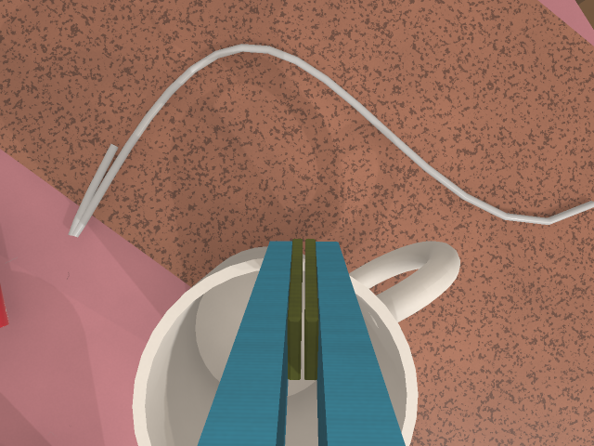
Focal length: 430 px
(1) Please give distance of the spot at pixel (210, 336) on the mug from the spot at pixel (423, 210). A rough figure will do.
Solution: 5 inches
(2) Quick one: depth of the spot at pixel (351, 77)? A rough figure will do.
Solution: 8 inches
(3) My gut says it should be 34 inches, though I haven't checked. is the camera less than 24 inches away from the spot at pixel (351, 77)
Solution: yes
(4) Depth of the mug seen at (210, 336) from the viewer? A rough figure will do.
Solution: 8 inches
